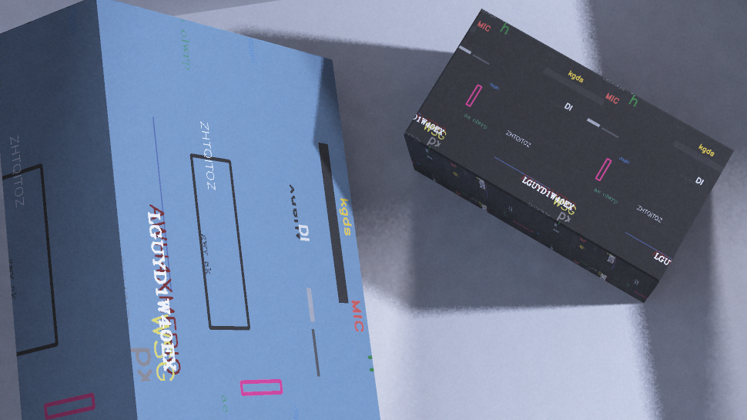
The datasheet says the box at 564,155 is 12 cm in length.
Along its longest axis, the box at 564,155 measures 12 cm.
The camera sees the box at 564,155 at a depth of 62 cm.
